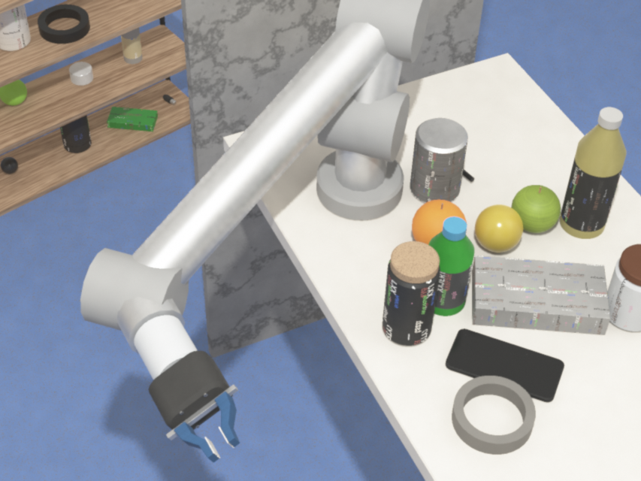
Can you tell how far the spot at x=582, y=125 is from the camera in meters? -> 2.85
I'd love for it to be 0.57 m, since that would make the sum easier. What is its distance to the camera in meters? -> 2.85
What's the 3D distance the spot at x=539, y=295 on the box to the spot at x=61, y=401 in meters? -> 1.11
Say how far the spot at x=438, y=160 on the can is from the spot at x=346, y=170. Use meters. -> 0.13
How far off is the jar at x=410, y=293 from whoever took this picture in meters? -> 1.43
